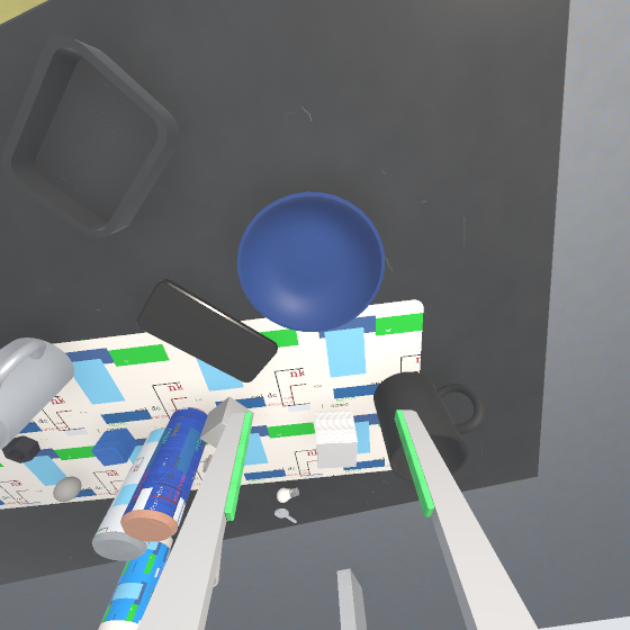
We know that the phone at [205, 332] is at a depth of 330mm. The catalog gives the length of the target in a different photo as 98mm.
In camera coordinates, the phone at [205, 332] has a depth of 330mm.
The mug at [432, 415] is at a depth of 315mm.
